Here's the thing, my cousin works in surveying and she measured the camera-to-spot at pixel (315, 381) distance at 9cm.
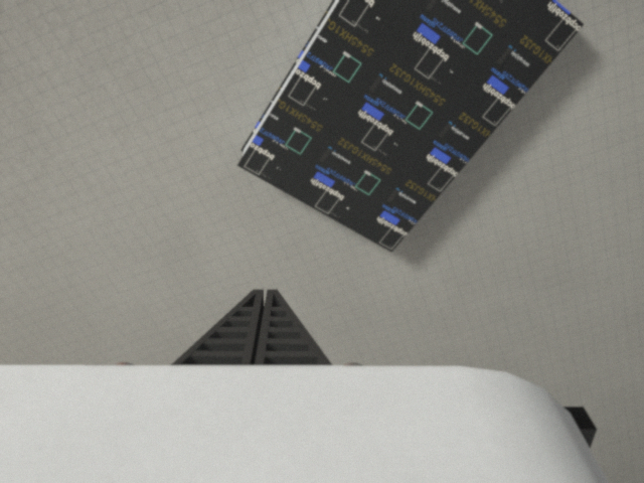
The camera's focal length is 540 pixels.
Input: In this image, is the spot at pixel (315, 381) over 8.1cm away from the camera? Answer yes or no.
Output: yes
